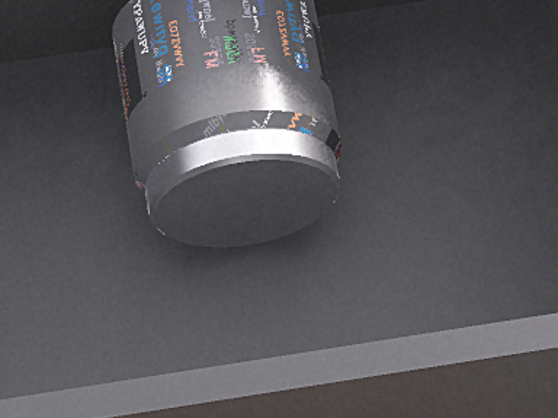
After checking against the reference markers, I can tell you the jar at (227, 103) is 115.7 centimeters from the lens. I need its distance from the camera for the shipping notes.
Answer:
115.7 centimeters
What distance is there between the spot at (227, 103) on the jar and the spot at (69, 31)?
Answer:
About 12.5 centimeters
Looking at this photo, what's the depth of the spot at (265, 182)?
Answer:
About 117 centimeters
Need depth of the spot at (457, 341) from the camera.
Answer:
About 101.9 centimeters
